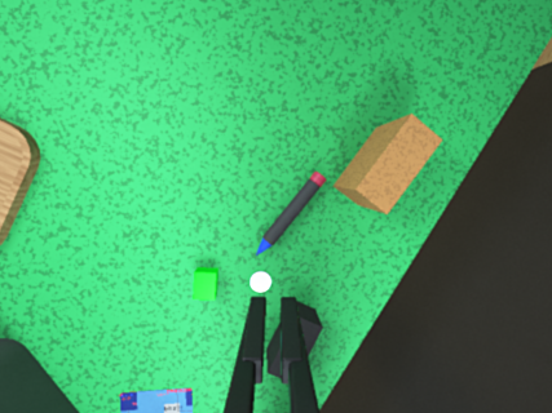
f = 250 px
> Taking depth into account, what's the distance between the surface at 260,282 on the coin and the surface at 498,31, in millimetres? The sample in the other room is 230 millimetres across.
432 millimeters
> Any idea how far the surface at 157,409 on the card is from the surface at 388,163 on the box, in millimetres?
401 millimeters
